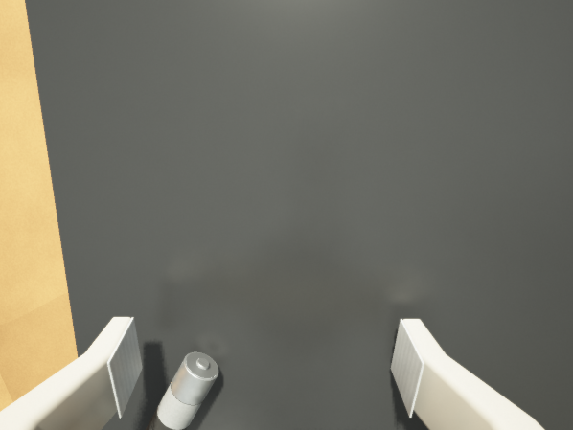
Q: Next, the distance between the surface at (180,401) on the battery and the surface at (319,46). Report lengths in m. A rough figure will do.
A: 0.13
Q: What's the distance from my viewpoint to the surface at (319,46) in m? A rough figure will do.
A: 0.12
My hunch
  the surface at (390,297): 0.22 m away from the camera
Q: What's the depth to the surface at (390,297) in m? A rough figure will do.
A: 0.13
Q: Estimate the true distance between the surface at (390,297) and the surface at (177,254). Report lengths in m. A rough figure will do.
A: 0.08
